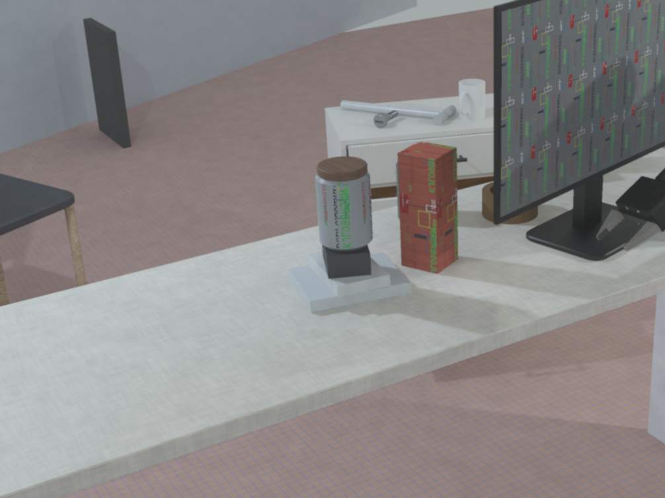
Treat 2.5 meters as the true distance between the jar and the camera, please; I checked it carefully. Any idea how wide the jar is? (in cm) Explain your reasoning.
Distance from the camera ≈ 250.0 cm (your figure)
Edges: (317, 204), (371, 202)
Size in the image = sqrt((371 - 317)^2 + (204 - 202)^2) = 54 px
Focal length ≈ 1160 px
True size = distance from the camera * size in the image / focal length = 250.0 * 54 / 1160 = 11.6 cm
